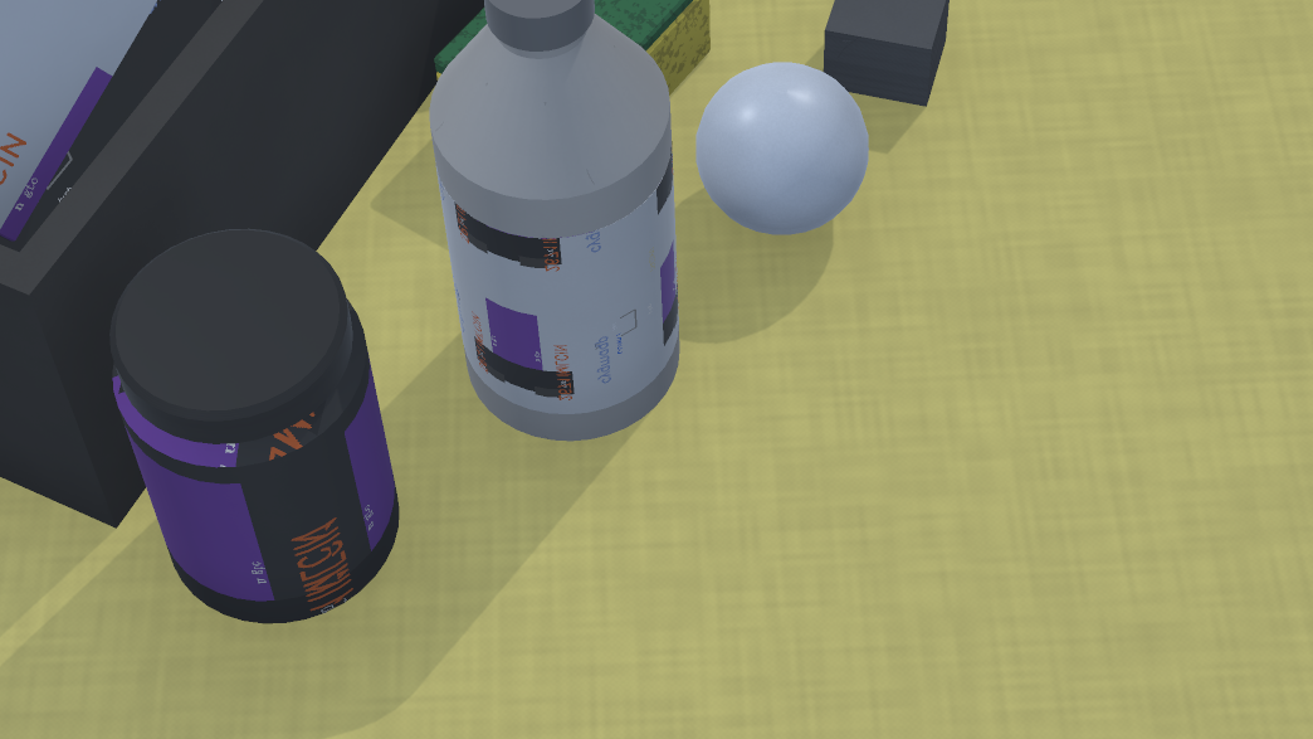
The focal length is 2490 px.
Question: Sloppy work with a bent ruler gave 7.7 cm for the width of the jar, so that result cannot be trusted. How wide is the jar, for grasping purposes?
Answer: My estimate is 6.9 cm.

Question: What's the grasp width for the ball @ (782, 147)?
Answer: I'd say 5.5 cm.

